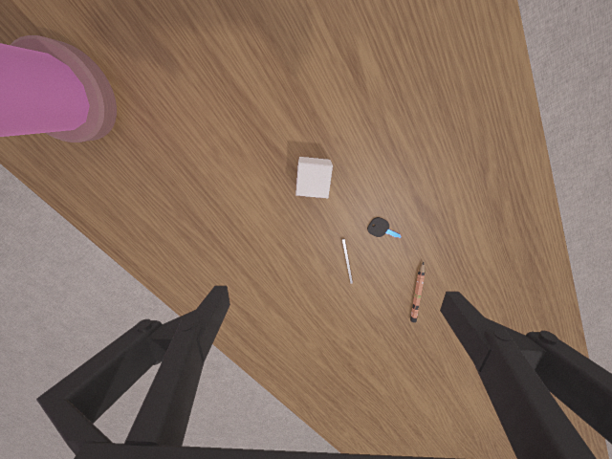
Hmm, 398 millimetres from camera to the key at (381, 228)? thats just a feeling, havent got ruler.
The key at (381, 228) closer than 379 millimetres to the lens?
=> Yes.
